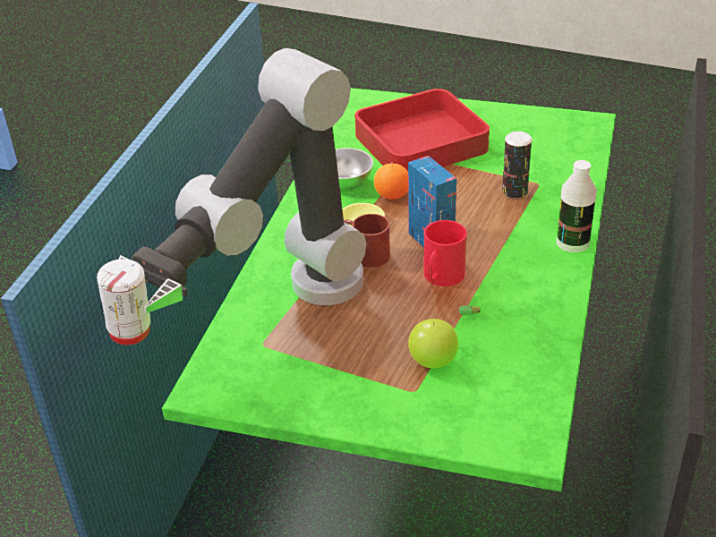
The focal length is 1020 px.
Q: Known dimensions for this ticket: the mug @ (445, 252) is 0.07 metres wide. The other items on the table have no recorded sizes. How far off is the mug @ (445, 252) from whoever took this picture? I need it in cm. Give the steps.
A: Actual size ~ 7.0 cm, as given
Edge pixels: (424, 253), (465, 253)
Size in pixels = 465 - 424 = 41 px
Distance from the camera = focal length * actual size / size in pixels = 1020 * 7.0 / 41 = 174.1 cm
